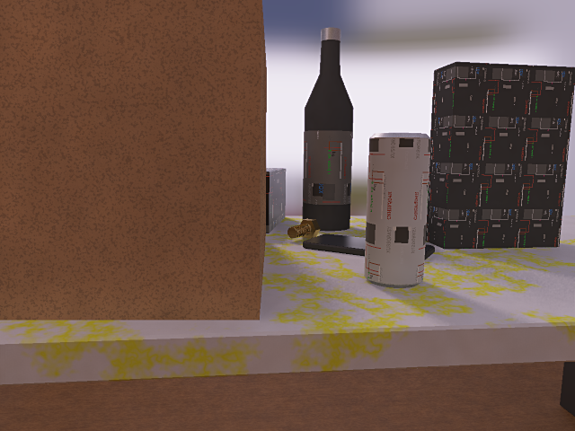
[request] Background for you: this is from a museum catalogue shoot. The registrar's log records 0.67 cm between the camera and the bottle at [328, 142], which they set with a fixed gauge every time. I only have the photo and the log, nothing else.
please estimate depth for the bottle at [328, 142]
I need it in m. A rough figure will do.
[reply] That 0.67 cm doesn't fit this picture. I'd estimate 0.67 metres.
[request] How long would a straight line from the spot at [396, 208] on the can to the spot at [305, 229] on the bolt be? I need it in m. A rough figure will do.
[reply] Around 0.24 metres.
